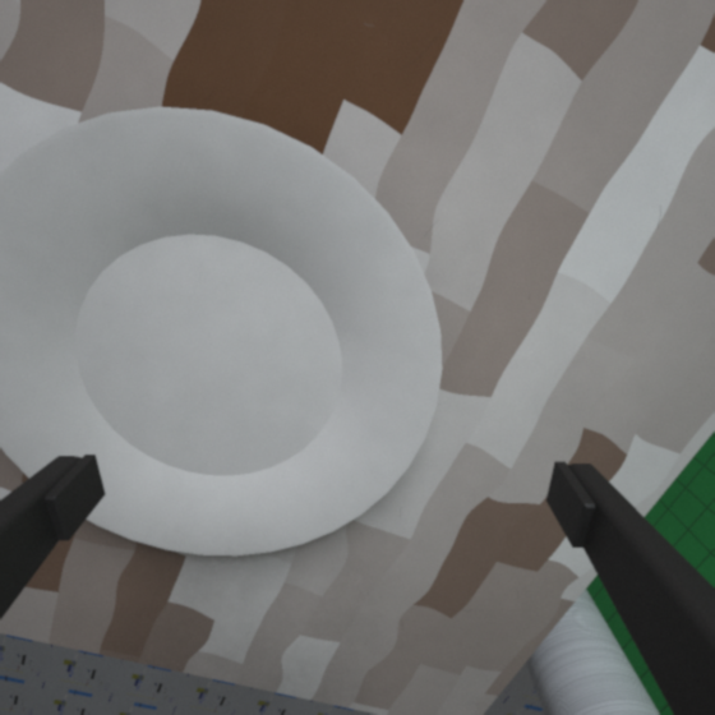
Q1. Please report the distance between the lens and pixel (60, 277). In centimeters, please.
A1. 20.5 cm

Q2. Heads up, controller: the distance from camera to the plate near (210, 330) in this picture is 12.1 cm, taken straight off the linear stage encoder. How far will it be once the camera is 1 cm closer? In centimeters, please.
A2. 11.1 cm

